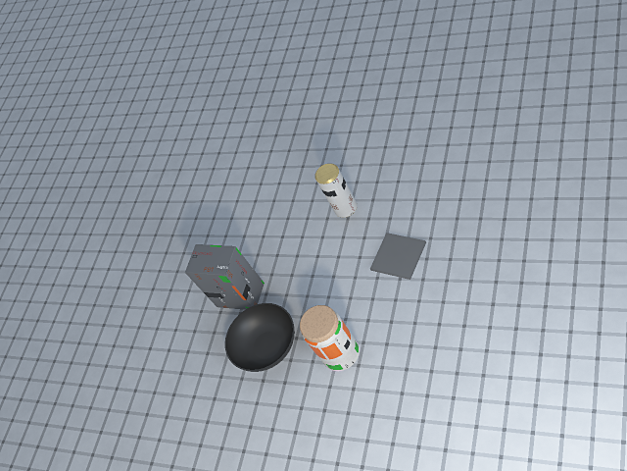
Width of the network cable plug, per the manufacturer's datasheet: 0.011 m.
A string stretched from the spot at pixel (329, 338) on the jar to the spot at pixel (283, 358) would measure 0.16 m.
